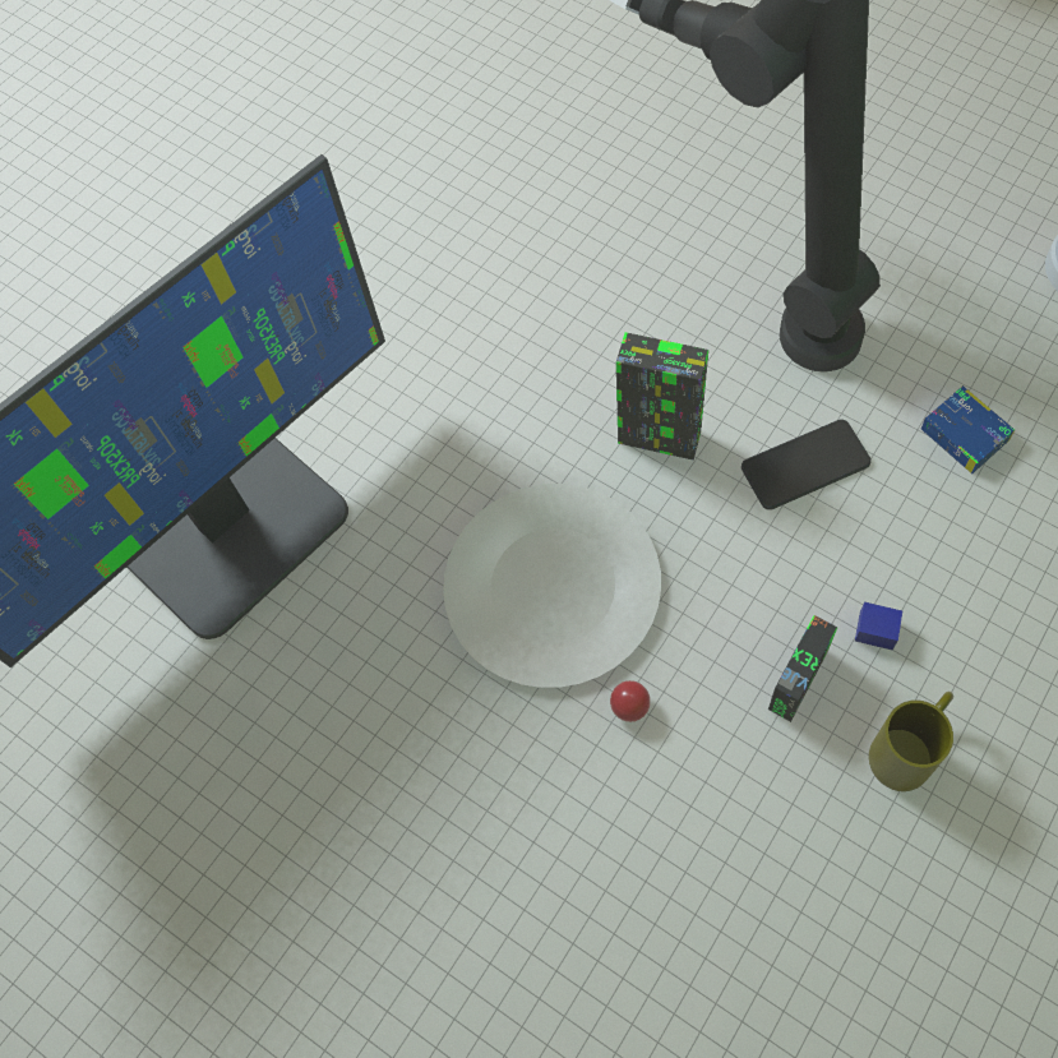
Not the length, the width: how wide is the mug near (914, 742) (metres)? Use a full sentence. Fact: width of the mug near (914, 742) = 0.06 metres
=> The true width of the mug near (914, 742) is 0.06 metres.
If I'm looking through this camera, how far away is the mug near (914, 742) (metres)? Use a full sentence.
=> The mug near (914, 742) is at a depth of 1.16 metres.
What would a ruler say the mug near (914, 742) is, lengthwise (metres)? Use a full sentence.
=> The span of the mug near (914, 742) along its longest direction is 0.1 metres.
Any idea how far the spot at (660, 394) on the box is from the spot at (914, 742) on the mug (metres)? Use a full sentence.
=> The segment joining the spot at (660, 394) on the box and the spot at (914, 742) on the mug has a length of 0.4 metres.
